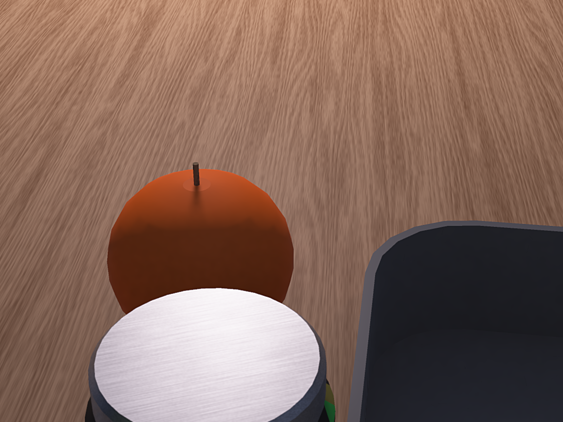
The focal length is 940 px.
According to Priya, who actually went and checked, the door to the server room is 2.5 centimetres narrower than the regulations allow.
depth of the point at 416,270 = 41.2 centimetres
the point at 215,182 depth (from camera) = 40.5 centimetres
